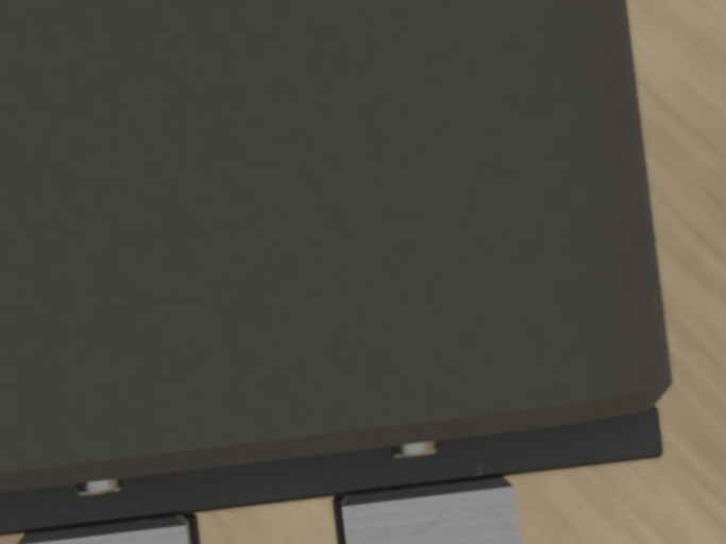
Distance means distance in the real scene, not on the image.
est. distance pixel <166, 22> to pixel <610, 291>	5.5 centimeters
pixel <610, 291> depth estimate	35.7 centimeters
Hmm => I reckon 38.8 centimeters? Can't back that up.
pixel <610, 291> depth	35.7 centimeters
